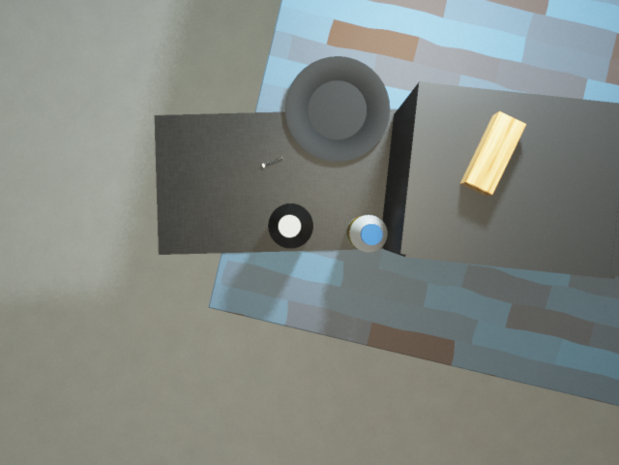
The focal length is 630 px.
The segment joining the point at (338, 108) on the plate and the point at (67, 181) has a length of 1.23 meters.
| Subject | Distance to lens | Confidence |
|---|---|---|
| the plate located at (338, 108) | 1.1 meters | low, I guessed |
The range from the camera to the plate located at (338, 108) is 1.03 meters.
